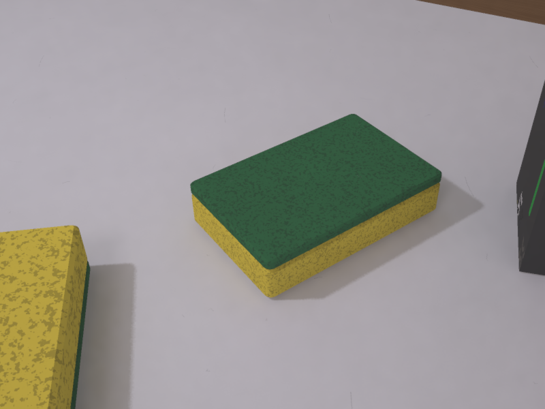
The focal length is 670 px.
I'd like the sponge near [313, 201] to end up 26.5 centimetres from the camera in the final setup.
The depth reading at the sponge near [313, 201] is 32.5 centimetres.
